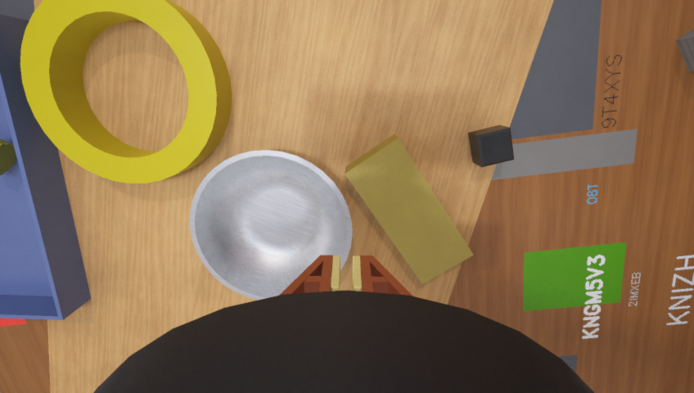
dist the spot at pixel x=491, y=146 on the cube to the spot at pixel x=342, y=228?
9.9 centimetres.
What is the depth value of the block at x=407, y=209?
20.6 centimetres.
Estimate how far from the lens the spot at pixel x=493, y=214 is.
23 centimetres.
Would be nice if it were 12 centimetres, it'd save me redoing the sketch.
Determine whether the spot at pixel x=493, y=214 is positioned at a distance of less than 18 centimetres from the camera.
No.
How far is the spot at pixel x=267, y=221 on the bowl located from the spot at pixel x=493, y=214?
15.1 centimetres.
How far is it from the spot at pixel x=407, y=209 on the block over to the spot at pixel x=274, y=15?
13.6 centimetres.
